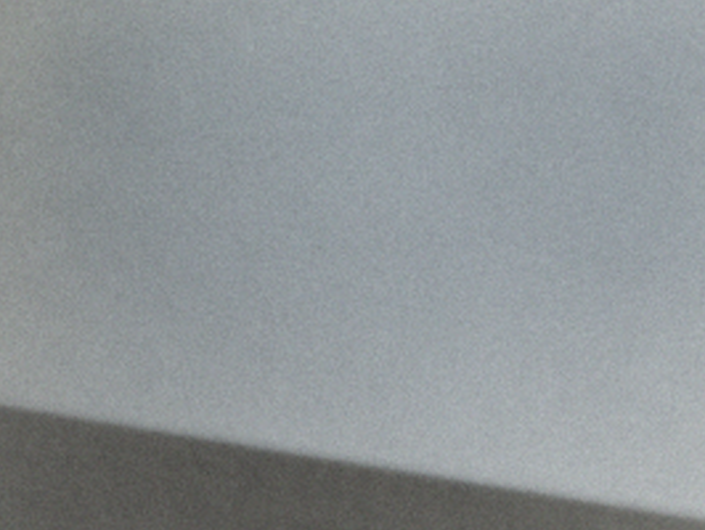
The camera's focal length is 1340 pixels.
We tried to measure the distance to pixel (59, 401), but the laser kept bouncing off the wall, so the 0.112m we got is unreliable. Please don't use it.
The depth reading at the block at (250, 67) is 0.09m.
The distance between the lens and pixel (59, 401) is 0.096m.
